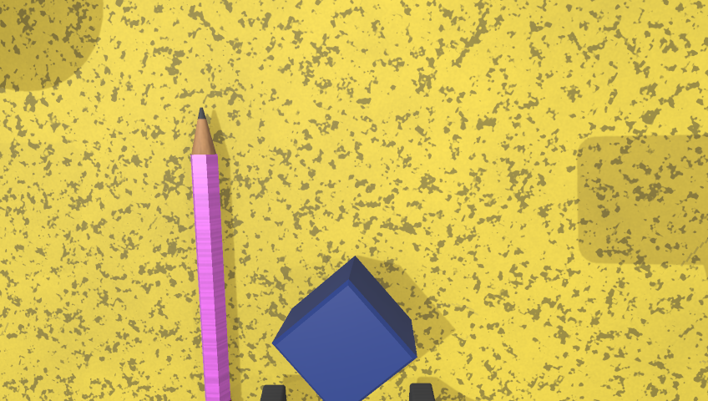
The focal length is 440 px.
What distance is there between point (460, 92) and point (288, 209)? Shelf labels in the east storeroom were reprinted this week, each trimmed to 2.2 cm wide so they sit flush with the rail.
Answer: Roughly 5.7 cm in a straight line.
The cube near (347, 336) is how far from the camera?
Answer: 10.2 cm.
